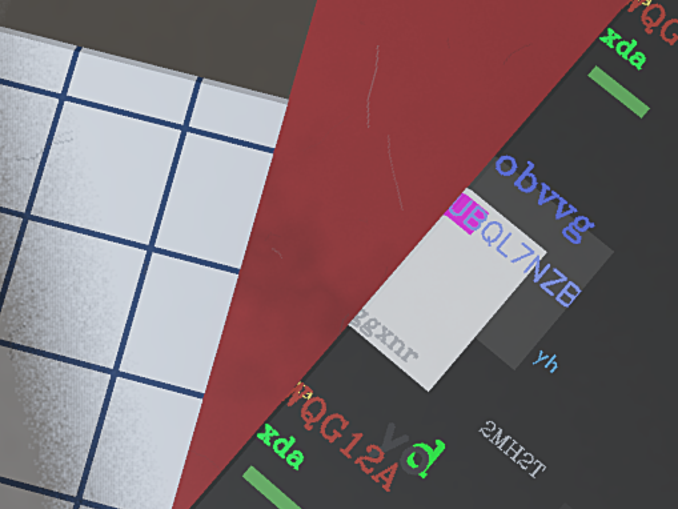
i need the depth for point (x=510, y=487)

0.27 m

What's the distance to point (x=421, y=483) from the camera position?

0.27 m

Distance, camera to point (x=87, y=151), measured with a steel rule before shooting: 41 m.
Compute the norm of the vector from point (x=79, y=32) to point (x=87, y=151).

0.94 m

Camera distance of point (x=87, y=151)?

That 41 m doesn't fit this picture. I'd estimate 0.382 m.

